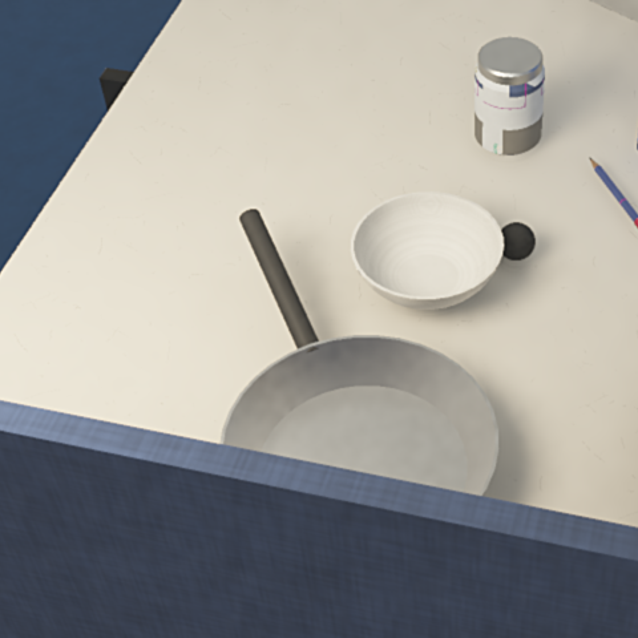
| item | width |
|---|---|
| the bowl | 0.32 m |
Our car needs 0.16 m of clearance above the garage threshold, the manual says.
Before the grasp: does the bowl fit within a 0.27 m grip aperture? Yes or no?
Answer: no
